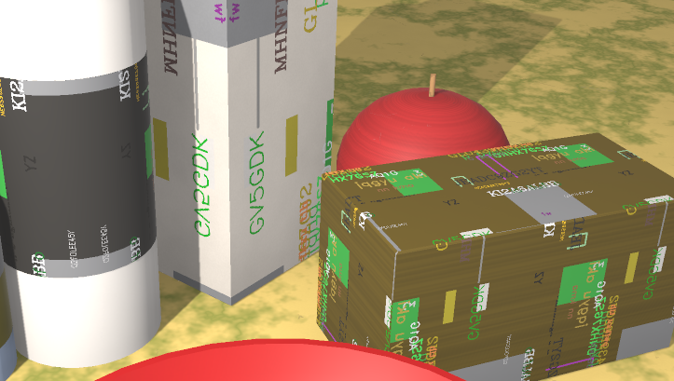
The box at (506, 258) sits 32.1 cm from the camera.
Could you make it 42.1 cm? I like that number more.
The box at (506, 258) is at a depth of 32.1 cm.
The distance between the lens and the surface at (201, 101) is 36 cm.
